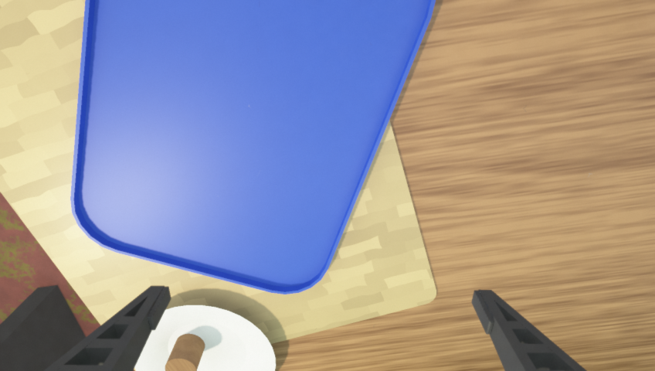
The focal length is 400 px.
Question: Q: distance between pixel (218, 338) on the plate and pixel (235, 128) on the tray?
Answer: 22 centimetres.

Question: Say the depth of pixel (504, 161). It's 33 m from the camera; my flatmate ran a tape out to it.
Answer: About 33 centimetres, going by the photo. Is 33 m a typo?

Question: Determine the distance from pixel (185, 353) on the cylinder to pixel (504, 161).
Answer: 34 centimetres.

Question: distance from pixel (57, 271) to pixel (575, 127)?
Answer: 161 centimetres.

